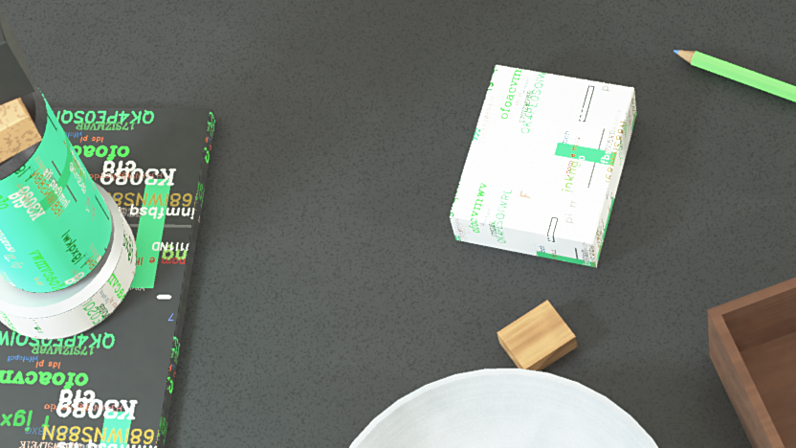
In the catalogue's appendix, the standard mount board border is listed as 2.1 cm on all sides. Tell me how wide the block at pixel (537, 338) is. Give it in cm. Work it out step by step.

Depth ~ 99.3 cm
Endpoints: (511, 356), (564, 321)
Apparent size = sqrt((564 - 511)**2 + (356 - 321)**2) = 64 px
Focal length ~ 1990 px
Actual size = depth * apparent size / focal length = 99.3 * 64 / 1990 = 3.2 cm
